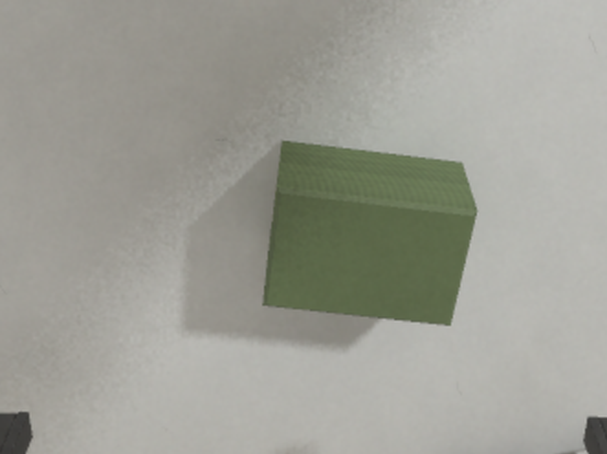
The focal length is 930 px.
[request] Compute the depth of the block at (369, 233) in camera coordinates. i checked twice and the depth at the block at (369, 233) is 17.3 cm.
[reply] 17.3 cm
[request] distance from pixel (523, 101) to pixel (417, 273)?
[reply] 4.1 cm
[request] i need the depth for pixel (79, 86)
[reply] 18.4 cm
